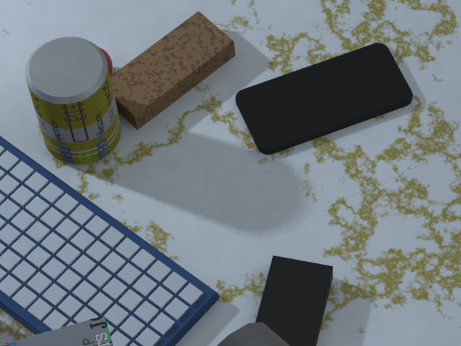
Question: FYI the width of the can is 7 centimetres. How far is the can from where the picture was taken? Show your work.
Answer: Actual size ≈ 7.0 cm (as stated)
Edges: (35, 112), (112, 90)
Apparent size = √((112 - 35)² + (112 - 90)²) = 80 px
Focal length ≈ 1630 px
Depth = focal length · actual size / apparent size = 1630 · 7.0 / 80 = 142.6 cm
